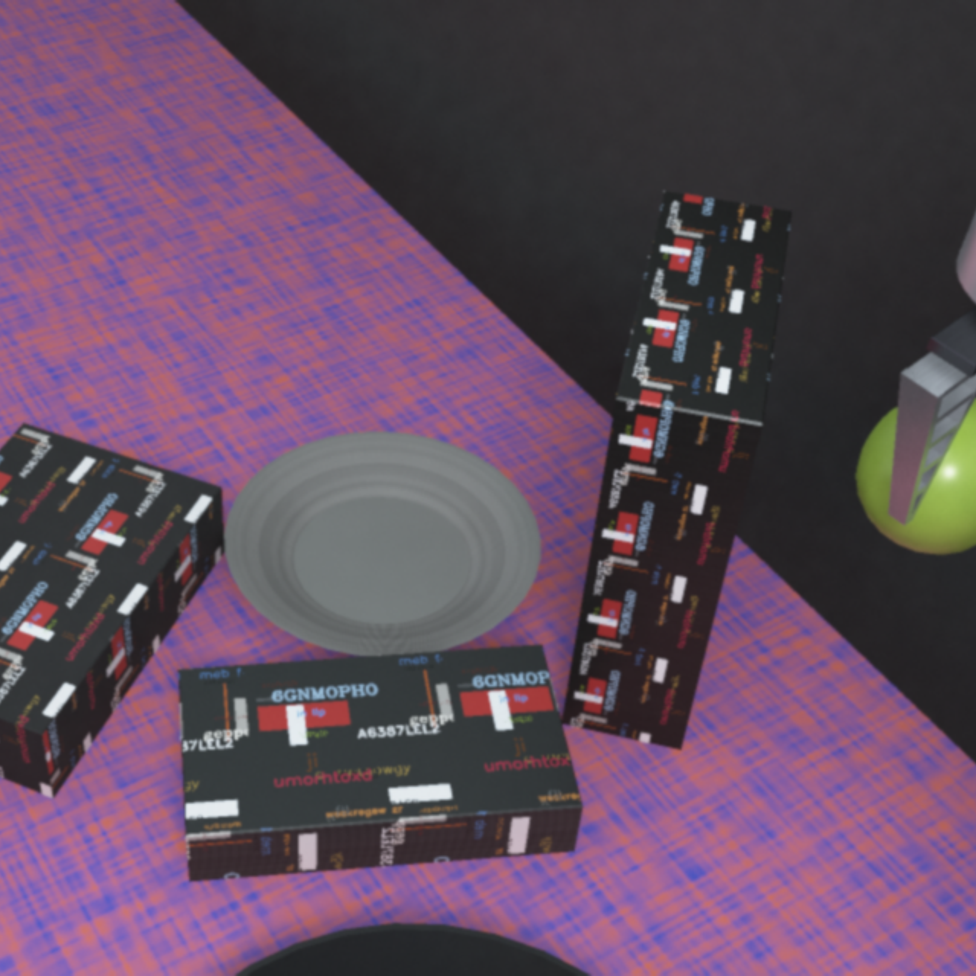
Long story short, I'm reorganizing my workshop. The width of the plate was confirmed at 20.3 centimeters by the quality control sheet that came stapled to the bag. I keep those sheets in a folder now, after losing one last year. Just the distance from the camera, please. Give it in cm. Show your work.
Actual size = 20.3 cm (from the question)
Endpoints: (224, 543), (539, 543)
Size in pixels = 539 − 224 = 315 px
Focal length ≈ 1680 px
Distance from the camera = focal length × actual size ÷ size in pixels = 1680 × 20.3 ÷ 315 = 108.3 cm
